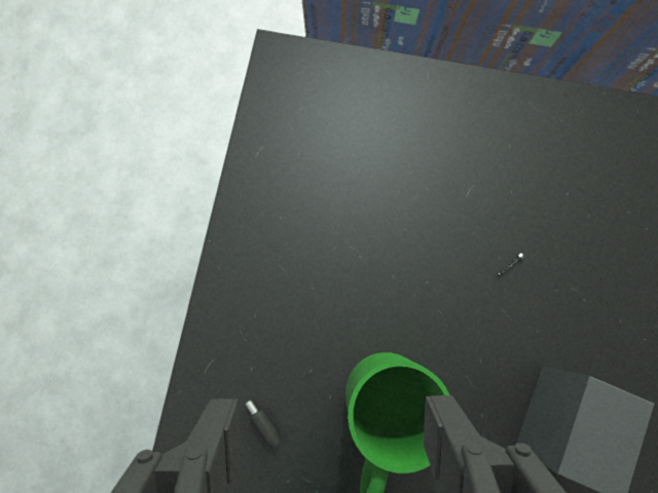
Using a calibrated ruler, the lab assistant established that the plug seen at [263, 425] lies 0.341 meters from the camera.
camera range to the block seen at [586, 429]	0.284 meters.
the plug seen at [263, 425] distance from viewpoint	0.341 meters.
